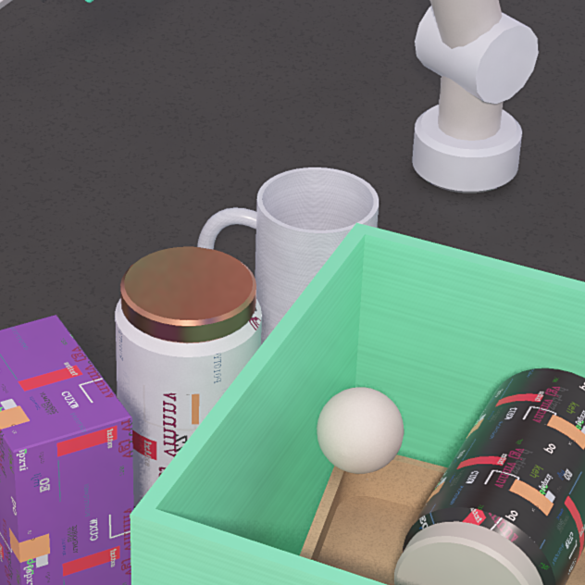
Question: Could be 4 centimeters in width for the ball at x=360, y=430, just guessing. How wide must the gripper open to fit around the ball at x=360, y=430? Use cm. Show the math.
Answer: Depth ≈ 102.5 cm
Endpoints: (317, 430), (403, 430)
Size in the image = 403 − 317 = 86 px
Focal length ≈ 2100 px
Actual size = depth × size in the image ÷ focal length = 102.5 × 86 ÷ 2100 = 4.2 cm
